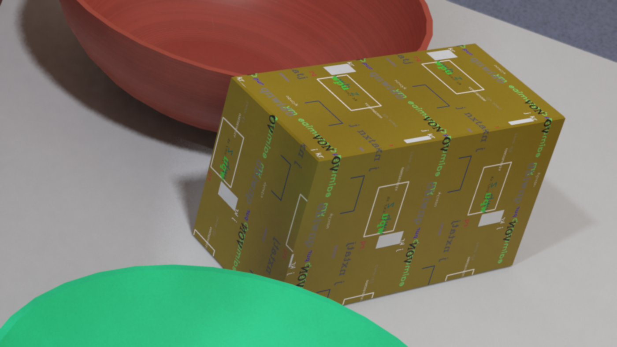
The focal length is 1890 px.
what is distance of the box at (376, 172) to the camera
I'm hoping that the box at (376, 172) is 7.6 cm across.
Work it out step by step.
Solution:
Physical span: about 9.6 cm
Edges: (362, 59), (394, 292)
Span in the image = sqrt((394 - 362)^2 + (292 - 59)^2) = 235 px
Distance = focal length * physical span / span in the image = 1890 * 9.6 / 235 = 77.2 cm
